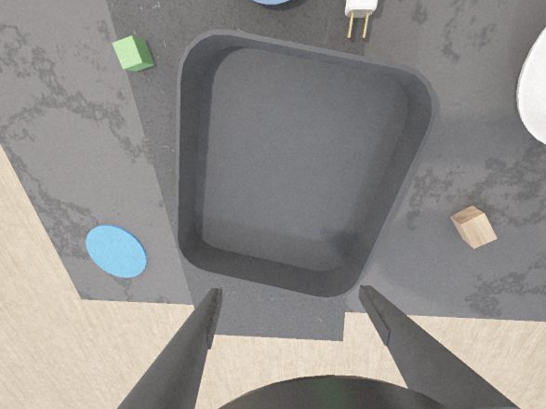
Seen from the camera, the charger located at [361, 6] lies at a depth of 20 cm.
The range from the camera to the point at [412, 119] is 24 cm.
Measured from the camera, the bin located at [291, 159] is 28 cm away.
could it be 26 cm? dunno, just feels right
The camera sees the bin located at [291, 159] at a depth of 28 cm.
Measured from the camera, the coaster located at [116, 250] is 37 cm away.
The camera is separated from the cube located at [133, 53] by 24 cm.
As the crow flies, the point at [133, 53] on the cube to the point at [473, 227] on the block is 40 cm.
